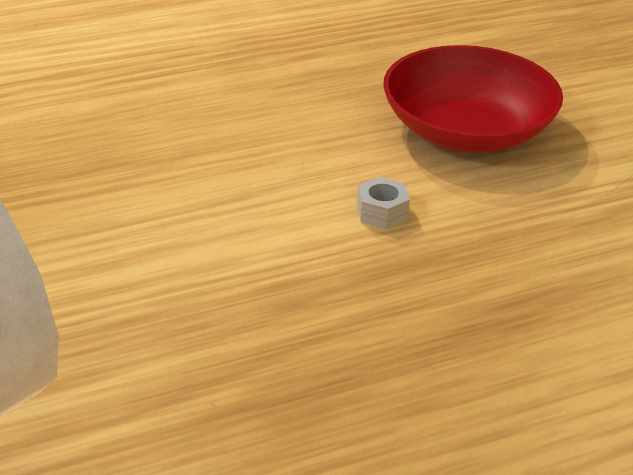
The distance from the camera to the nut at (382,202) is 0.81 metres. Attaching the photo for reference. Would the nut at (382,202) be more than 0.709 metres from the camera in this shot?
yes
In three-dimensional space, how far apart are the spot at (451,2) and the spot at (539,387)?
0.527 metres
